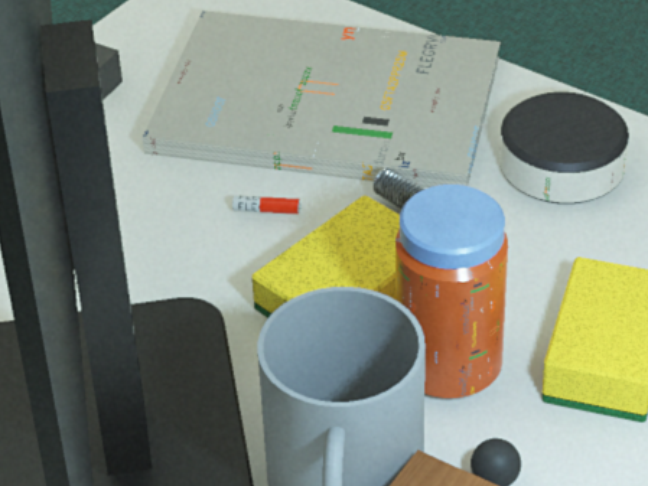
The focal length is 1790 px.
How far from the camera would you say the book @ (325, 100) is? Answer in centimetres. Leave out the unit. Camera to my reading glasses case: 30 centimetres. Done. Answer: 124.9
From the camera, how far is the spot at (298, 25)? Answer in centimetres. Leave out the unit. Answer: 131.7
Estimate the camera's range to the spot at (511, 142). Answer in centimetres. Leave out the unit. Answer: 117.8
